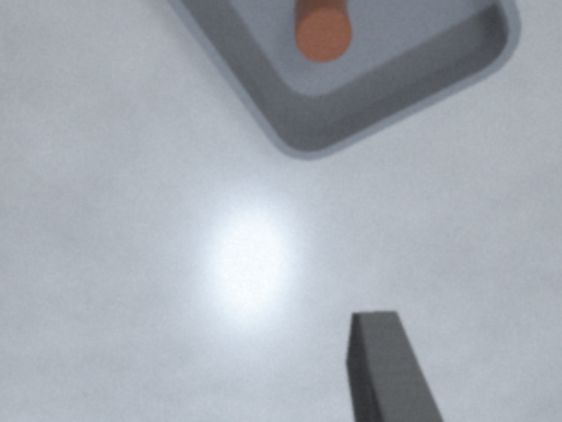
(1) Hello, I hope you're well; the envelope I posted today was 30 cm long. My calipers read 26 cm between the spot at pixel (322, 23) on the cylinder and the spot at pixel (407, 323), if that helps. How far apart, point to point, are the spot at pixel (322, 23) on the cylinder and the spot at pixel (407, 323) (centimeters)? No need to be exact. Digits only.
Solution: 26
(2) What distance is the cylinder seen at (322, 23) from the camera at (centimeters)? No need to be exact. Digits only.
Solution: 28
